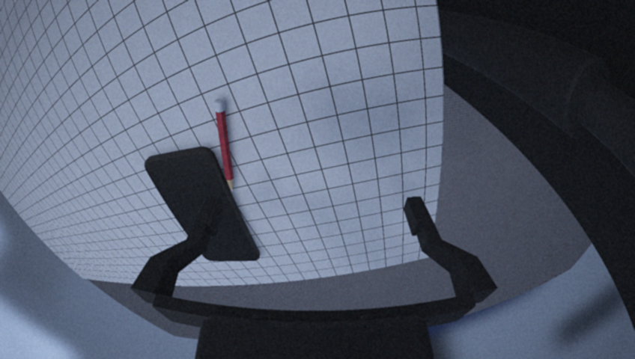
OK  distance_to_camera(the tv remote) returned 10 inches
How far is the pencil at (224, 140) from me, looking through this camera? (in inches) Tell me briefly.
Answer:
Maybe 6.9 inches.
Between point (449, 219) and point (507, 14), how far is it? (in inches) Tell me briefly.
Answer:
approx 65.6 inches
